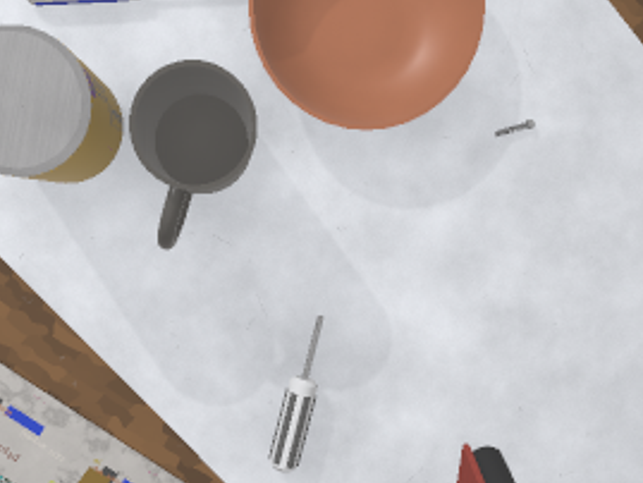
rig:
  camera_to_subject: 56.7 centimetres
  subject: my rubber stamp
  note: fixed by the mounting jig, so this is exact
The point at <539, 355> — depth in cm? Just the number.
49.7
